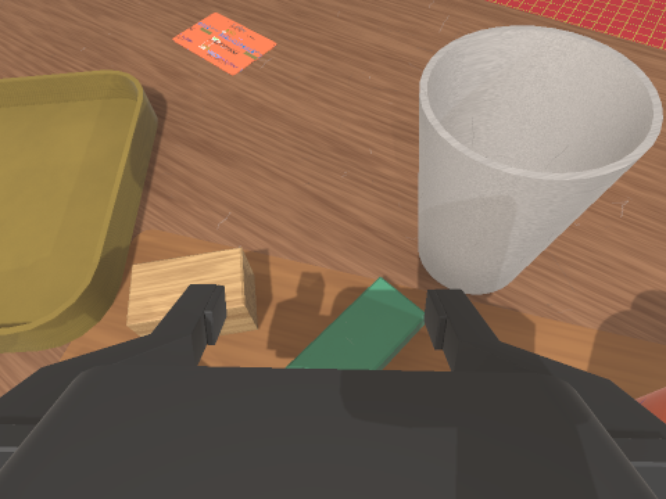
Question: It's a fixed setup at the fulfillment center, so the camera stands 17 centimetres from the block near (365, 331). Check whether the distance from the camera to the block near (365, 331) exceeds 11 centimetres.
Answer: Yep.

